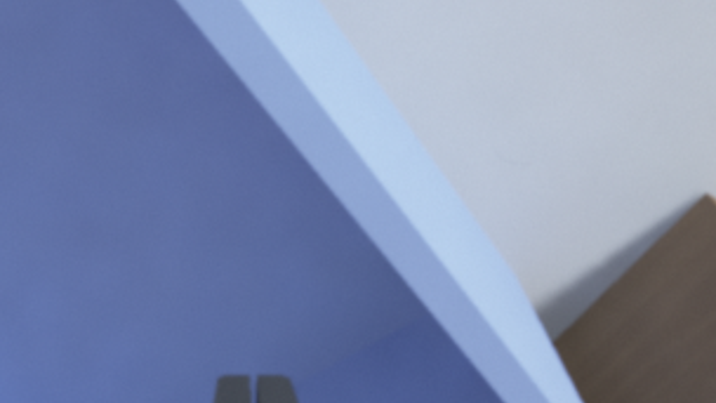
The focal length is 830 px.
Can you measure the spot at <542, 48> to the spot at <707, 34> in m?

0.04 m

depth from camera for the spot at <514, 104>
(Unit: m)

0.22 m

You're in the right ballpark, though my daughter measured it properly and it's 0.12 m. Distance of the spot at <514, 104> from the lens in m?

0.12 m

